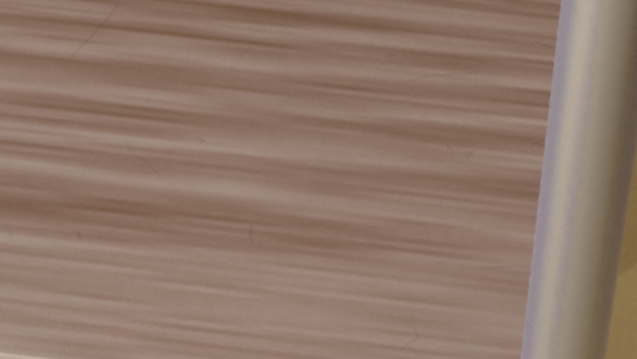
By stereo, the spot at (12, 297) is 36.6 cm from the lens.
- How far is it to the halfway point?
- 18.3 cm
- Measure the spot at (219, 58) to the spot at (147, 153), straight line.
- 2.1 cm
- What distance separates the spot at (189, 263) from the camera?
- 37 cm
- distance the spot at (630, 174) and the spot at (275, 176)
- 8 cm
